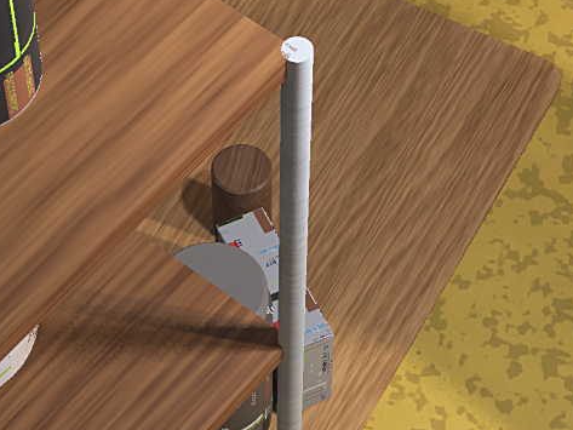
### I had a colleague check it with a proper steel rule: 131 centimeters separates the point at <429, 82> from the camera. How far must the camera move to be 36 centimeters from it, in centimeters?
95 centimeters

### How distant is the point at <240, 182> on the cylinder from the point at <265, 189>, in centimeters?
1.5 centimeters

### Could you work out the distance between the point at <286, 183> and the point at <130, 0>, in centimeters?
10.1 centimeters

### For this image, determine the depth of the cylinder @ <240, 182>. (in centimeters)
120 centimeters

